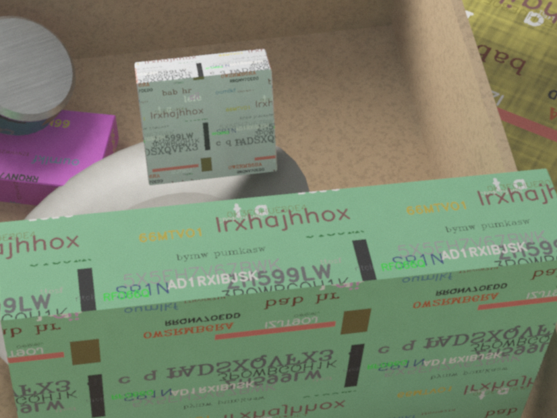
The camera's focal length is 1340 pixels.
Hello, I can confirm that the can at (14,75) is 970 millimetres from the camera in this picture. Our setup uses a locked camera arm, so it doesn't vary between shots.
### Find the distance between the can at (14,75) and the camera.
970 millimetres

